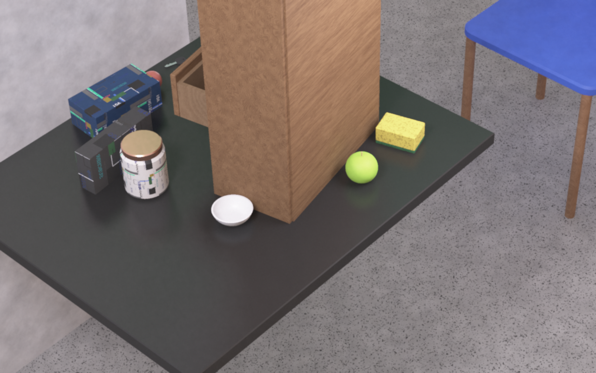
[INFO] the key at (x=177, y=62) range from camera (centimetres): 298
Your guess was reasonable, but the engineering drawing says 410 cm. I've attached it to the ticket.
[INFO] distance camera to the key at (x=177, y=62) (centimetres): 410
